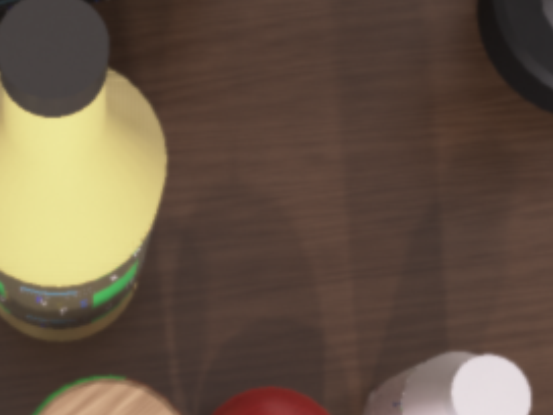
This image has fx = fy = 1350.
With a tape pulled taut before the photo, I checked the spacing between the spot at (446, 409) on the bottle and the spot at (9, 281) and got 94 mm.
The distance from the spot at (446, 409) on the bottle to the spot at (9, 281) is 94 mm.
